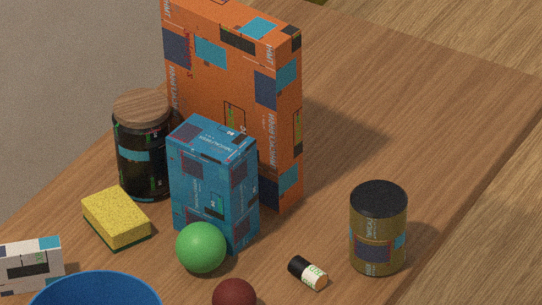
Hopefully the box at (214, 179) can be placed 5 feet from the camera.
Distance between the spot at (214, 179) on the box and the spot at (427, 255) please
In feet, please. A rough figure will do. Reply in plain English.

Straight-line distance, the spot at (214, 179) on the box to the spot at (427, 255): 1 foot.

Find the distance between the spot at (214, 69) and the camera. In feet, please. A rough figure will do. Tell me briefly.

The depth of the spot at (214, 69) is 6 feet.

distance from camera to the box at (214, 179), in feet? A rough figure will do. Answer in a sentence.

The distance from the camera to the box at (214, 179) is 6 feet.

